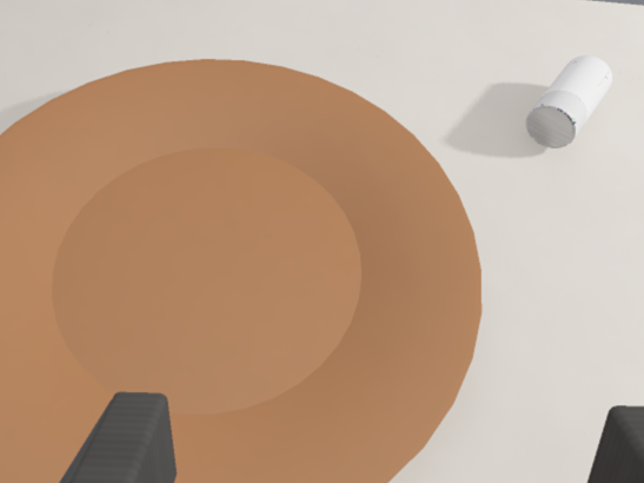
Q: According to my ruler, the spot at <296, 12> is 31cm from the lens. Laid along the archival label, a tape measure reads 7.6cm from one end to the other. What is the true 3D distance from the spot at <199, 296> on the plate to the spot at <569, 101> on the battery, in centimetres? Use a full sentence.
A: The vector from the spot at <199, 296> on the plate to the spot at <569, 101> on the battery has a length of 17.9 centimetres.
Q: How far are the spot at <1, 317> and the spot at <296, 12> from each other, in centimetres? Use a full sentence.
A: Going straight from the spot at <1, 317> to the spot at <296, 12> covers 21.1 centimetres.
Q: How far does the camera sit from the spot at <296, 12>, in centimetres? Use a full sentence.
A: The distance between the lens and the spot at <296, 12> is 31 centimetres.
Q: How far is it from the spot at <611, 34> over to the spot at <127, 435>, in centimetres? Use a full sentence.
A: Taking depth into account, the spot at <611, 34> and the spot at <127, 435> are 33.8 centimetres apart.
